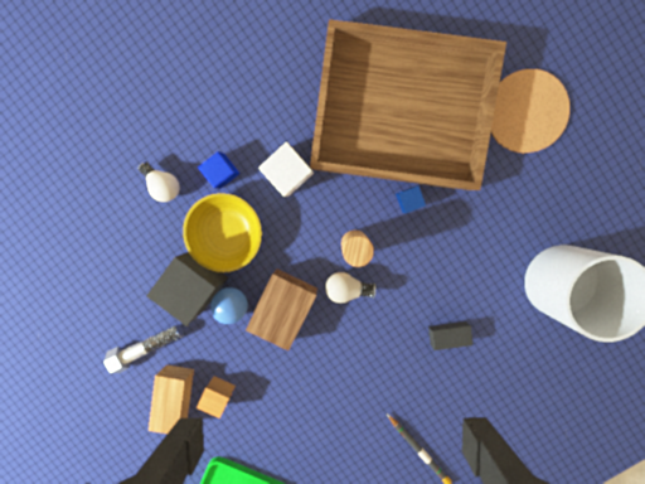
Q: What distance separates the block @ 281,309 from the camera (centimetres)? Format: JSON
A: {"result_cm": 43.2}
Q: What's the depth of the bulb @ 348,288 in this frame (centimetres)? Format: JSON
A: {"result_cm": 43}
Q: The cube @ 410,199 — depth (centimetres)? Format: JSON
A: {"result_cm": 42.6}
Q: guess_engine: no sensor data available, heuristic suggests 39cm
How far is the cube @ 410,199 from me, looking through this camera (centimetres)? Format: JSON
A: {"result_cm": 42.6}
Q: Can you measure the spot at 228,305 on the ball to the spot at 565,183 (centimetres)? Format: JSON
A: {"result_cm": 38.9}
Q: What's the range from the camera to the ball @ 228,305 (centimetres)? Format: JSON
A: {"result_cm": 42.8}
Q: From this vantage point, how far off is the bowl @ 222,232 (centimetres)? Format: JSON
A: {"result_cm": 45.4}
